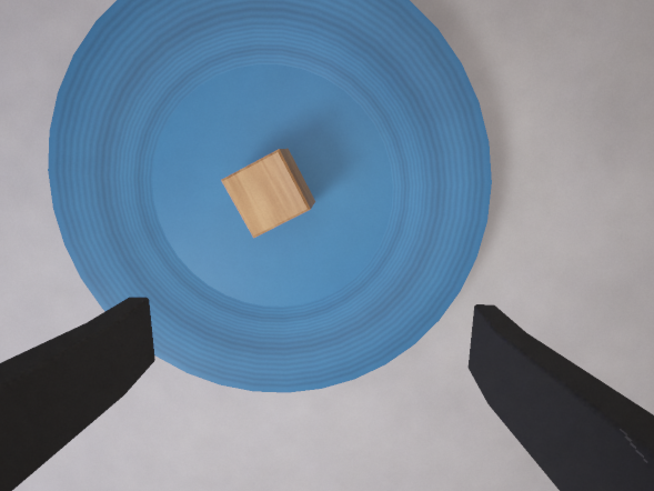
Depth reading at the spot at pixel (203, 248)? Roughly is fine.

~24 cm

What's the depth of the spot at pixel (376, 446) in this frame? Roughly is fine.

~27 cm

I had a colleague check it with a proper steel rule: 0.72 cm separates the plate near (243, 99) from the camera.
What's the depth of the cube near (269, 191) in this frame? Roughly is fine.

~20 cm

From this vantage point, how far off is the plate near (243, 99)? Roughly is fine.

0.72 cm can't be right. It looks like about 22 cm.

